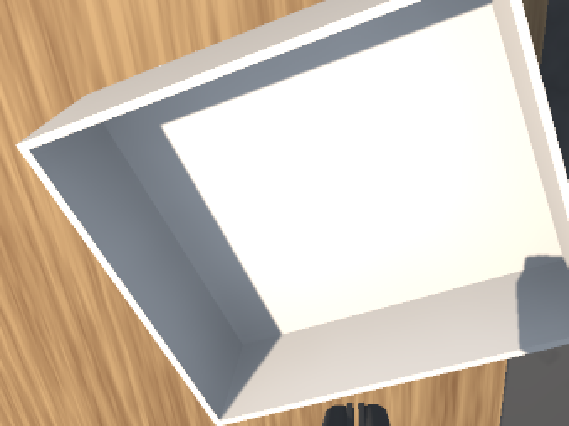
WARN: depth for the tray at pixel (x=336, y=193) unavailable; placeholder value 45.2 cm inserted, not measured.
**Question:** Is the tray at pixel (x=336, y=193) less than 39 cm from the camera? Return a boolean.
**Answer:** true

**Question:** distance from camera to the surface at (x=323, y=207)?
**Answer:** about 18.6 cm

